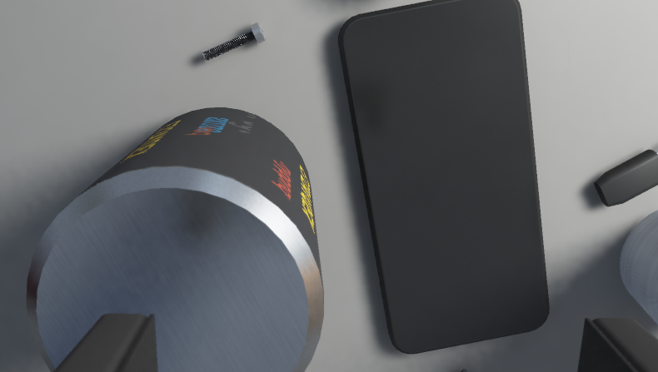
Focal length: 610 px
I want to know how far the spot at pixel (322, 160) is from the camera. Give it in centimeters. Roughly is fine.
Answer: about 25 cm
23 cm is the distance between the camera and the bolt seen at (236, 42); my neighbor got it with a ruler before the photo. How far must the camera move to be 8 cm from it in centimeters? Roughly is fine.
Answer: 15 cm
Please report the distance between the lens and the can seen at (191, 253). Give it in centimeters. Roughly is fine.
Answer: about 14 cm
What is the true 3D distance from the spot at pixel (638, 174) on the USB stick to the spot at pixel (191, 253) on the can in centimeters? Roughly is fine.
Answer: about 19 cm
